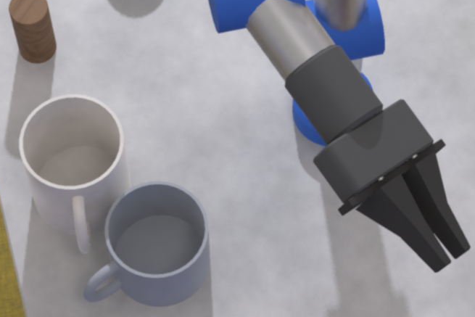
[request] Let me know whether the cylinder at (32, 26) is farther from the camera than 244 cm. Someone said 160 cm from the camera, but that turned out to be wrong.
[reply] no
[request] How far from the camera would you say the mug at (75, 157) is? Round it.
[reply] 164 cm
